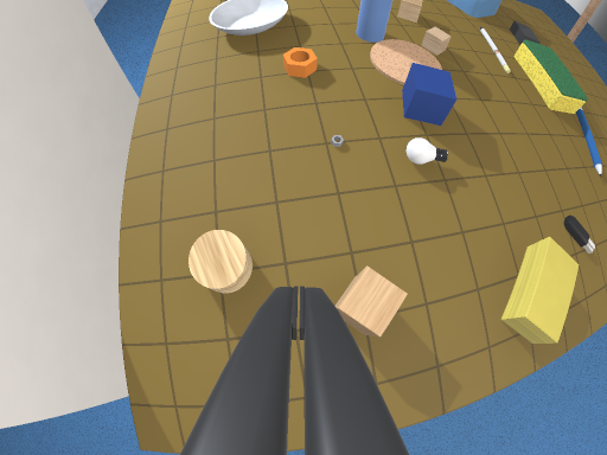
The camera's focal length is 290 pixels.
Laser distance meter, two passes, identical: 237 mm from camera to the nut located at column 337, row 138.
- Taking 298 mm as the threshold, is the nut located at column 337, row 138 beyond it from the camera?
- no
